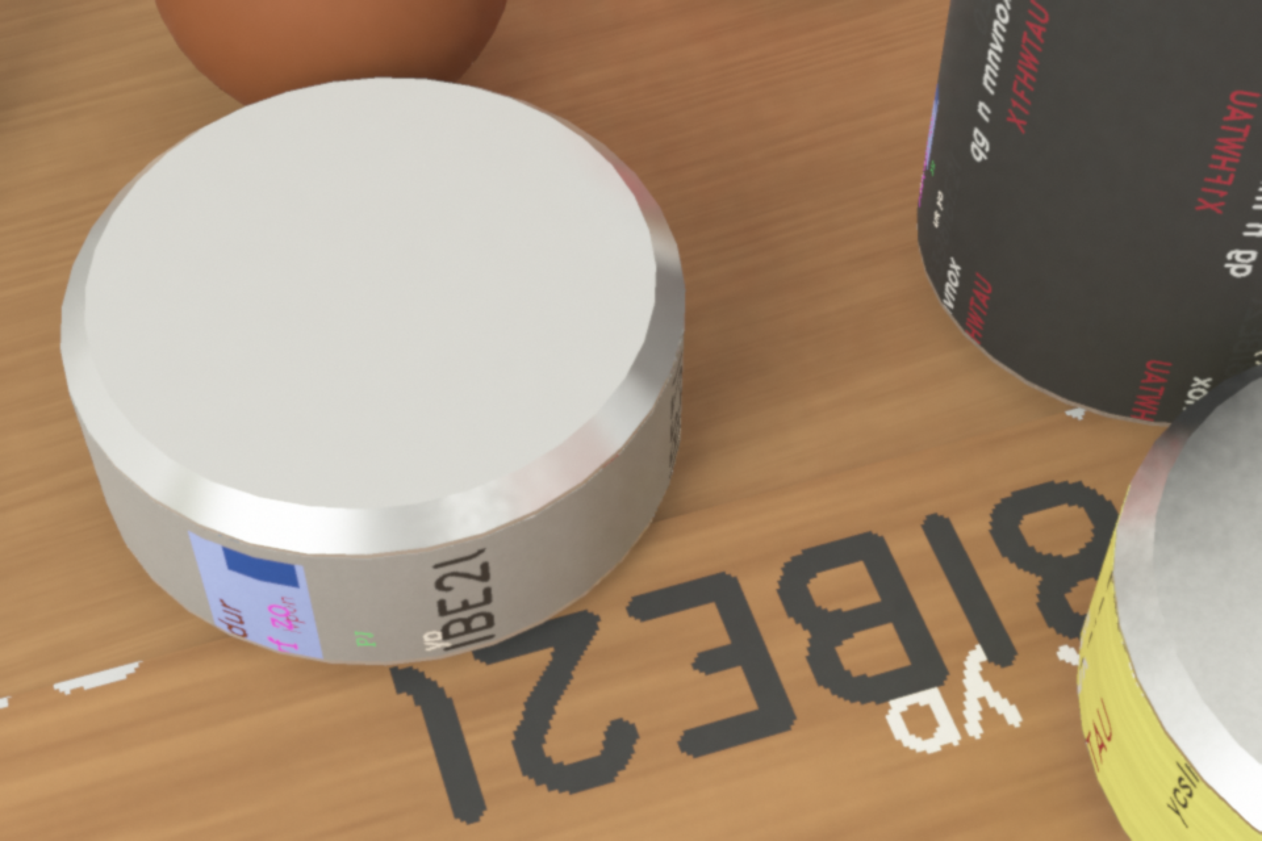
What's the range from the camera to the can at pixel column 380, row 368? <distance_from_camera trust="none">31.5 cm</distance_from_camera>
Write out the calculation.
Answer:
Actual size ~ 8.2 cm
Endpoints: (64, 362), (681, 380)
Size in pixels = sqrt((681 - 64)**2 + (380 - 362)**2) = 617 px
Focal length ~ 2110 px
Distance from the camera = focal length * actual size / size in pixels = 2110 * 8.2 / 617 = 28.0 cm
